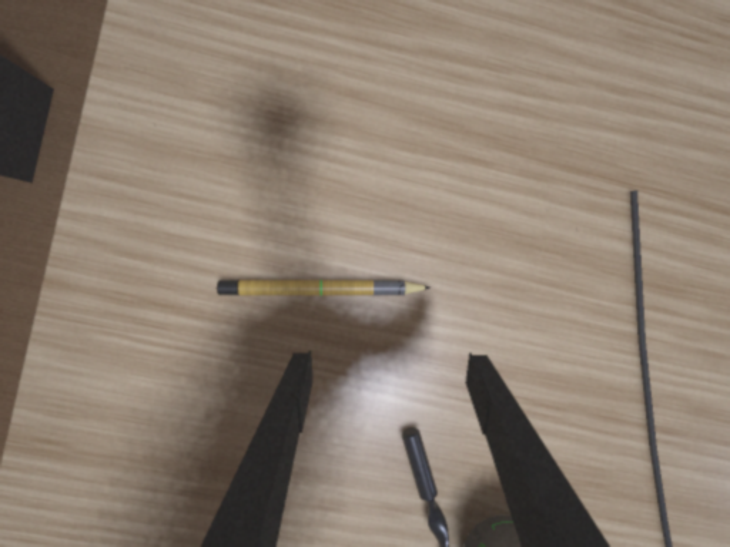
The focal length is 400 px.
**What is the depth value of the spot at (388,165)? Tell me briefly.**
Approximately 26 cm.

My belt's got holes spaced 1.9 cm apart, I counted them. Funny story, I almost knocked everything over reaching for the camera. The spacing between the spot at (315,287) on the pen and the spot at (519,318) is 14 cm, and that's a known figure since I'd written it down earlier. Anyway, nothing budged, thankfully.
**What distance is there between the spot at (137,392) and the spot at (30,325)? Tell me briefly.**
Straight line: 106 cm.

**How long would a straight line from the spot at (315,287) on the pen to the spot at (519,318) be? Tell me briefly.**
The answer is 14 cm.

